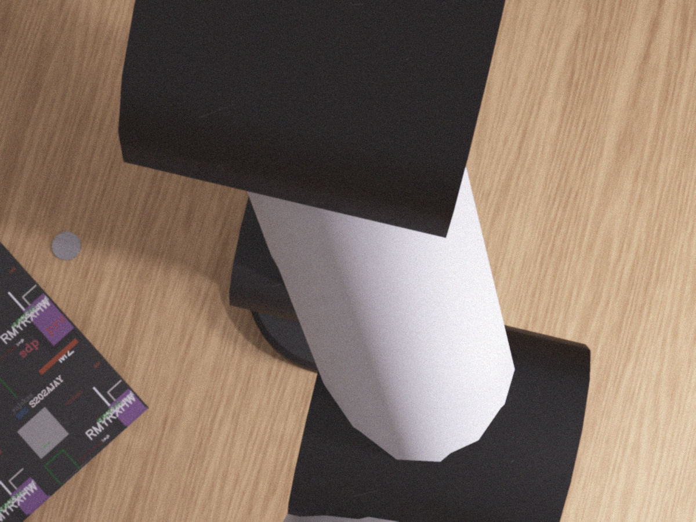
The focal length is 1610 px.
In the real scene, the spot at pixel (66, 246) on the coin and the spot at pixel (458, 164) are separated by 64.2 cm, point to point.
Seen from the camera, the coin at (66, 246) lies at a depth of 103.2 cm.
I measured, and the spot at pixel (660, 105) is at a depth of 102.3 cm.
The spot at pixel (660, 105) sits 102.3 cm from the camera.
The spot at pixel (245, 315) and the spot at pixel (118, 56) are 18.5 cm apart.
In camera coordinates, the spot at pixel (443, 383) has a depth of 51.8 cm.
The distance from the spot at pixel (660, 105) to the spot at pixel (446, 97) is 64 cm.
